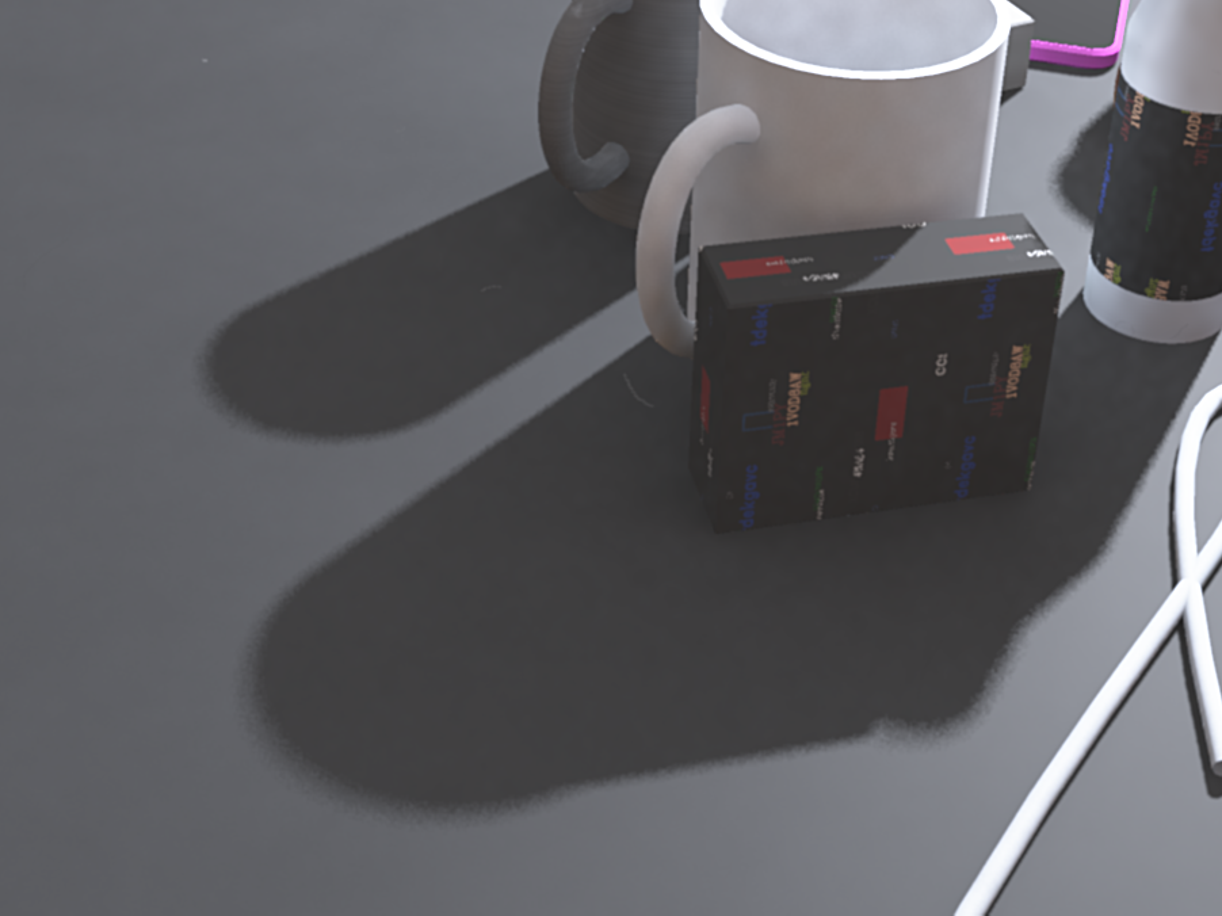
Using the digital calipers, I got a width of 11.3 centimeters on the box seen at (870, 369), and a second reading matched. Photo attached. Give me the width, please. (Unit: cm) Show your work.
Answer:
Real span ≈ 11.3 cm (from the question)
Answer: 11.3 cm
